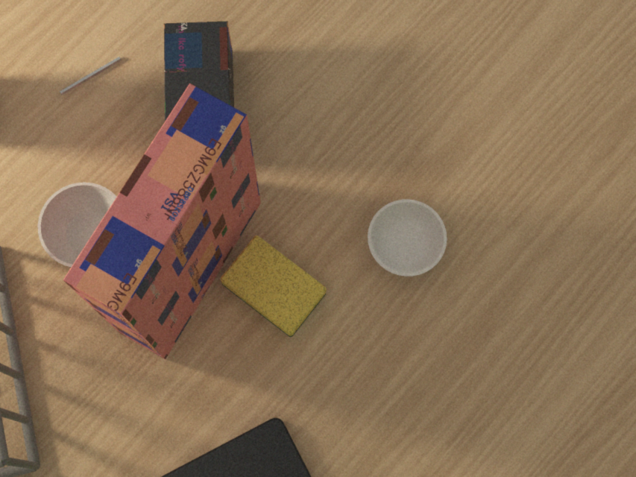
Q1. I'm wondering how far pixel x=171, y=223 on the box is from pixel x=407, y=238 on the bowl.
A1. 13.4 inches or so.

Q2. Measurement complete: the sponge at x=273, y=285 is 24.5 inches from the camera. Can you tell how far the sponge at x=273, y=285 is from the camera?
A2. You said it's 24.5 inches.

